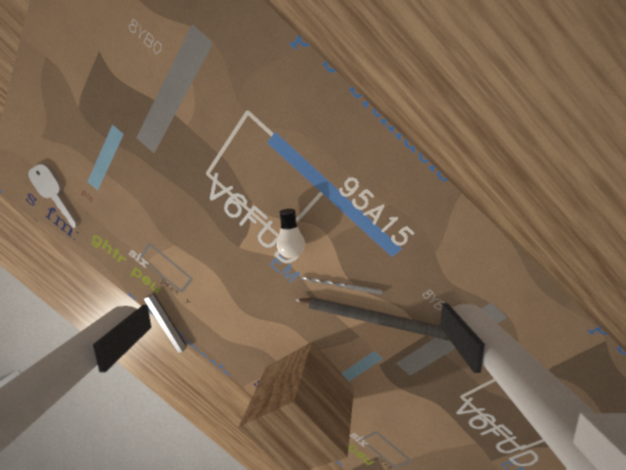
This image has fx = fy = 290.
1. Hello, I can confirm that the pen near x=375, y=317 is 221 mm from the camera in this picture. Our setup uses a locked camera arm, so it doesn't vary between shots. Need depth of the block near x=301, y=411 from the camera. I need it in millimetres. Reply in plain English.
In camera coordinates, the block near x=301, y=411 has a depth of 201 mm.
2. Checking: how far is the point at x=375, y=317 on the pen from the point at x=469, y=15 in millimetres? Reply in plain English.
Straight-line distance, the point at x=375, y=317 on the pen to the point at x=469, y=15: 195 mm.
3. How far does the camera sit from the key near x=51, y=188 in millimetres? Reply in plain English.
The range from the camera to the key near x=51, y=188 is 248 mm.
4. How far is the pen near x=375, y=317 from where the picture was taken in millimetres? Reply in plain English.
The pen near x=375, y=317 is at a depth of 221 mm.
